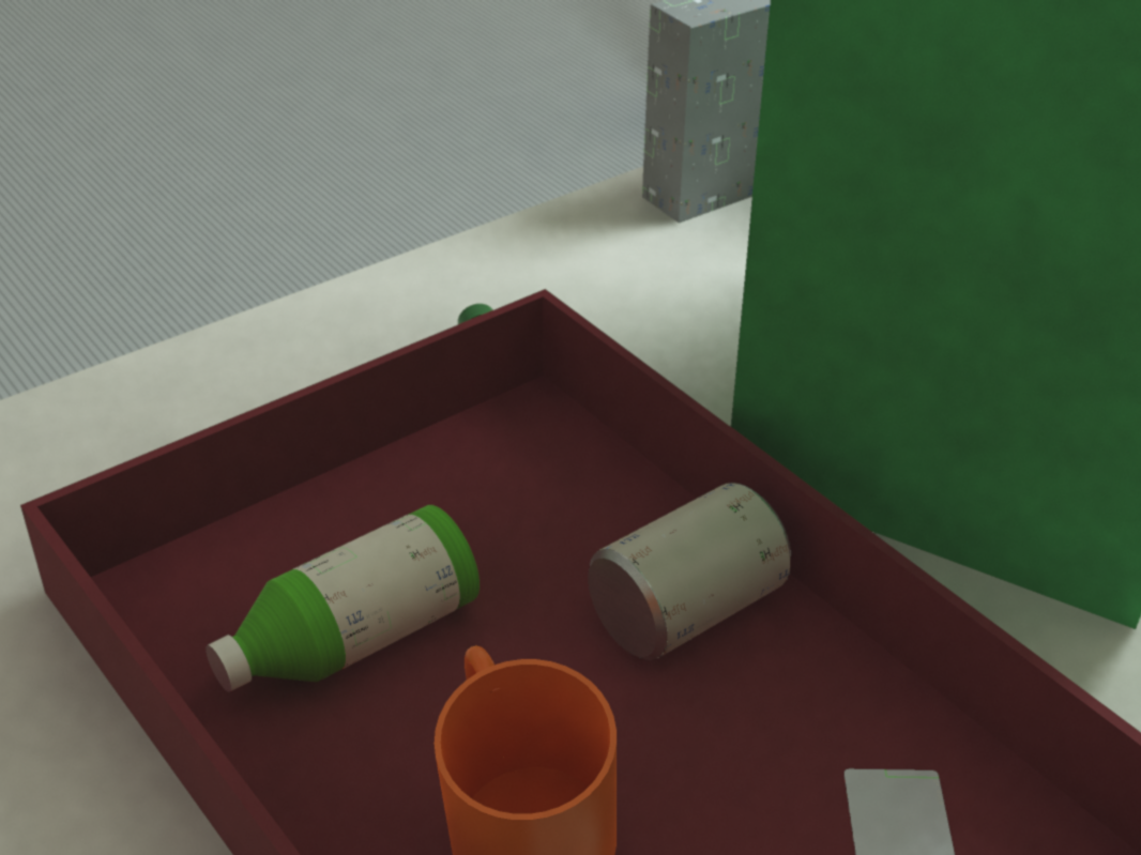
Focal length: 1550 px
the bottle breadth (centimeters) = 6.5
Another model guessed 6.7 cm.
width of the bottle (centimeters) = 6.5
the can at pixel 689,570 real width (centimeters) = 7.2
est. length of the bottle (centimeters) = 16.6
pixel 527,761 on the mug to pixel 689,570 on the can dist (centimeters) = 15.9
